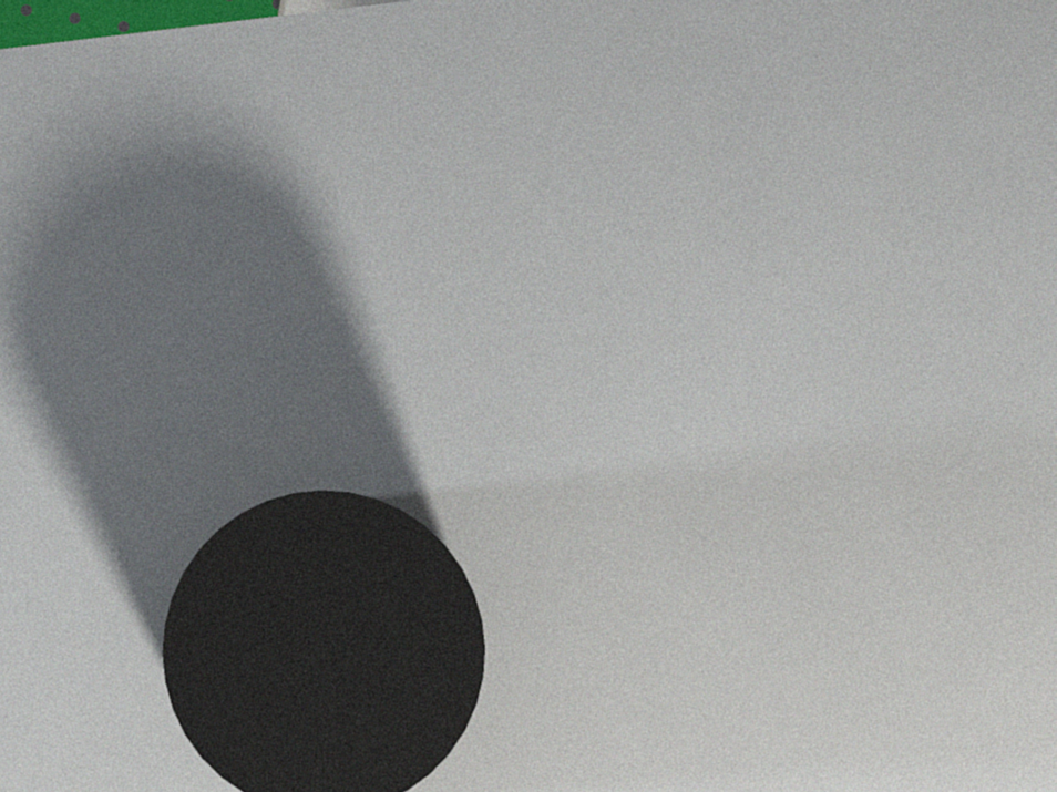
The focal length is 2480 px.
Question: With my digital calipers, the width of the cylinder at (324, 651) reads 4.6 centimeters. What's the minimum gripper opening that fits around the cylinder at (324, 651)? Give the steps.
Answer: Actual size ≈ 4.6 cm (given)
Answer: 4.6 cm
